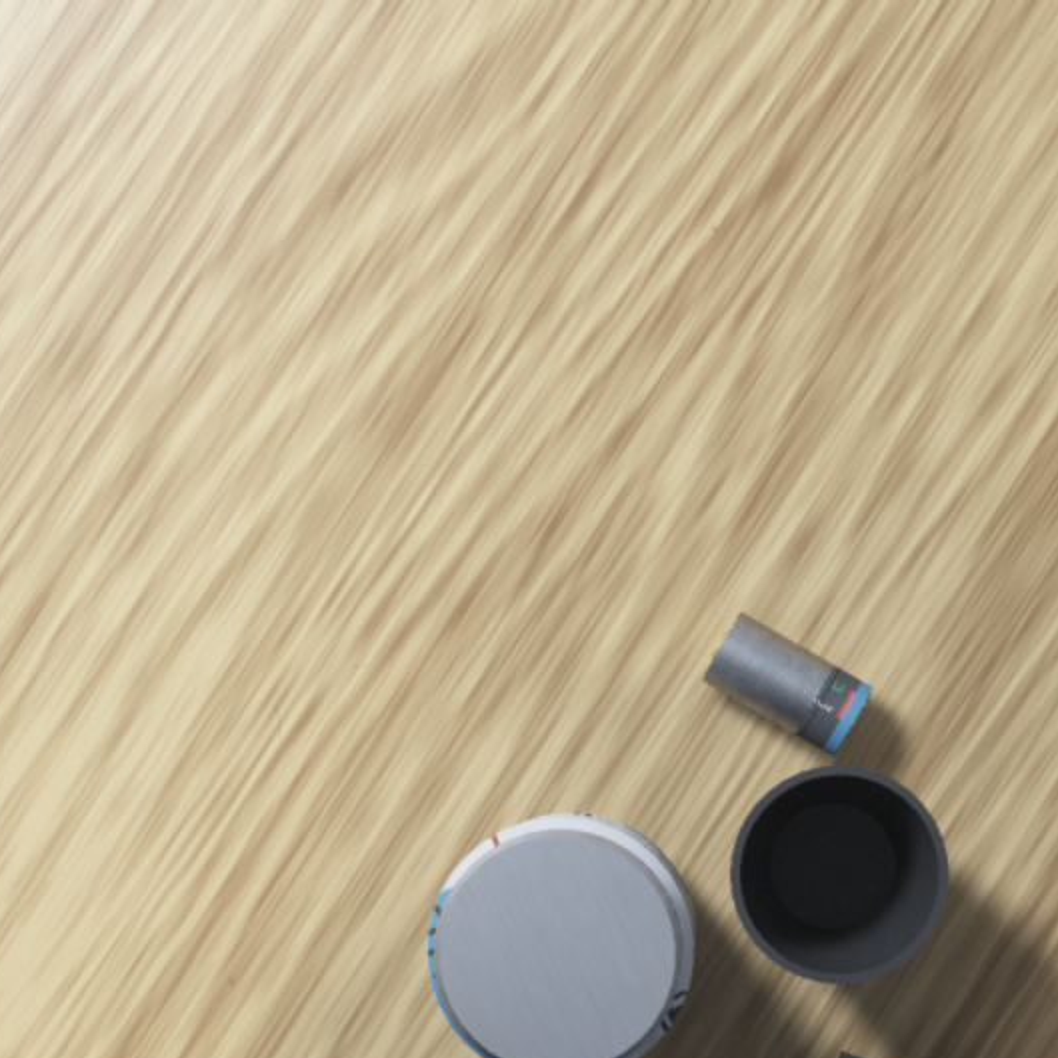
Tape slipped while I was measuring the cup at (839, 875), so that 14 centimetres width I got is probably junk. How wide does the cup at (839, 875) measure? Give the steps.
Depth ≈ 111.9 cm
Edge pixels: (762, 797), (916, 951)
Apparent size = sqrt((916 - 762)^2 + (951 - 797)^2) = 218 px
Focal length ≈ 3620 px
Actual size = depth * apparent size / focal length = 111.9 * 218 / 3620 = 6.7 cm
